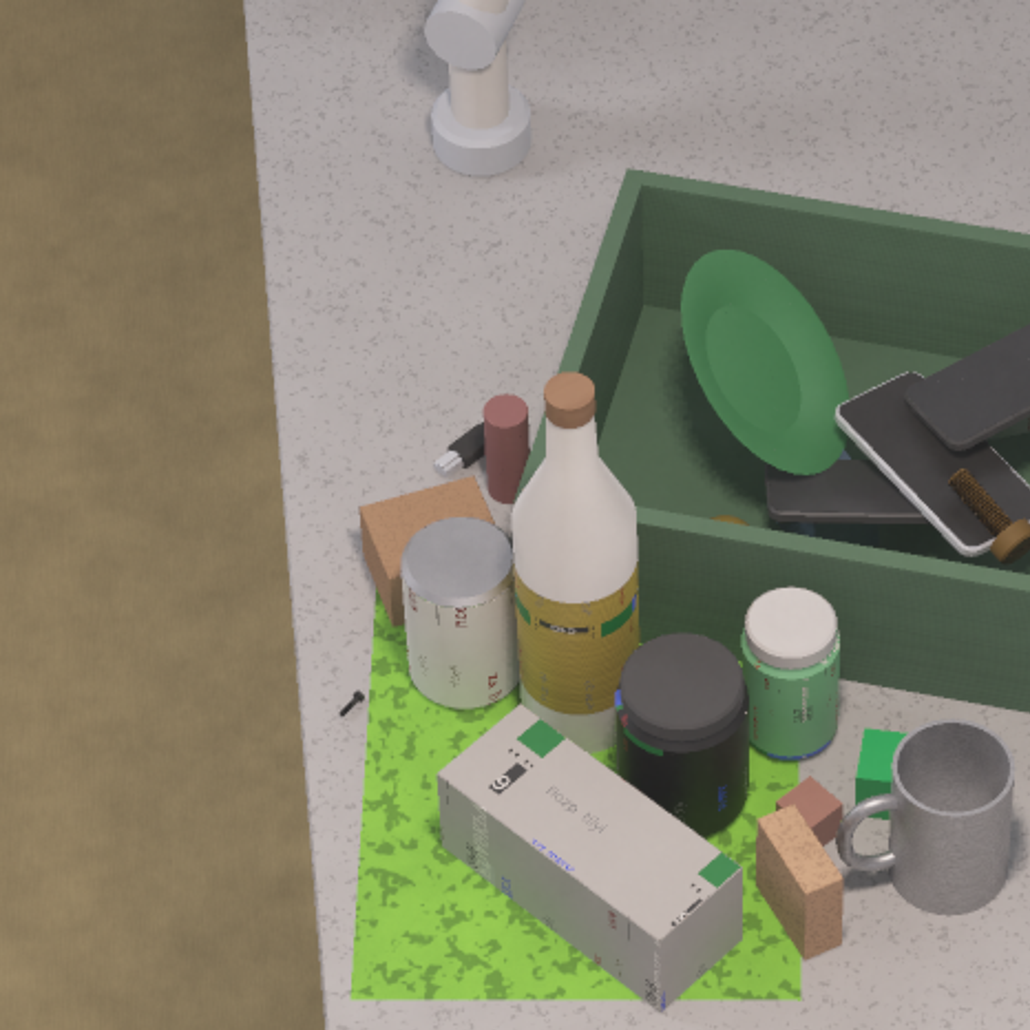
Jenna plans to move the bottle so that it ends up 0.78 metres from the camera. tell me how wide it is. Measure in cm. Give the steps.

Distance from the camera ≈ 293.4 cm
Opposite edges: (513, 565), (637, 559)
Size in the image = √((637 − 513)² + (565 − 559)²) = 124 px
Focal length ≈ 4830 px
Real size = distance from the camera × size in the image ÷ focal length = 293.4 × 124 ÷ 4830 = 7.5 cm
